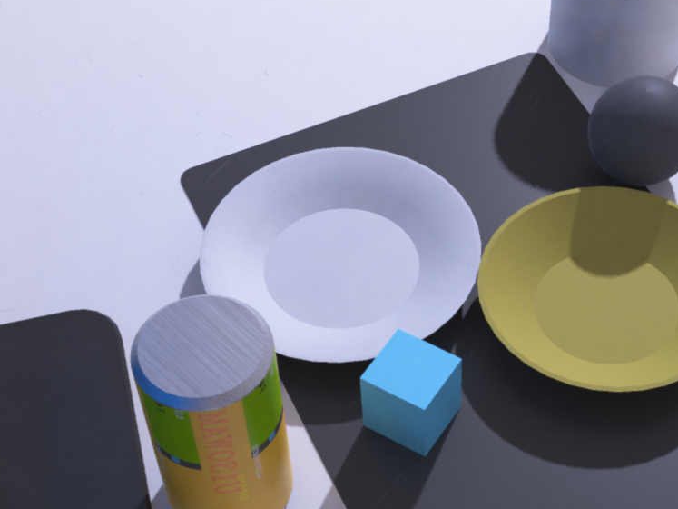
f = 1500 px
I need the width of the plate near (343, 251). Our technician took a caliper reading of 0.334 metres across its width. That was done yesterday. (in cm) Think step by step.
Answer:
Actual span ≈ 33.4 cm (as stated)
There's nothing to calculate: the width is 33.4 cm.
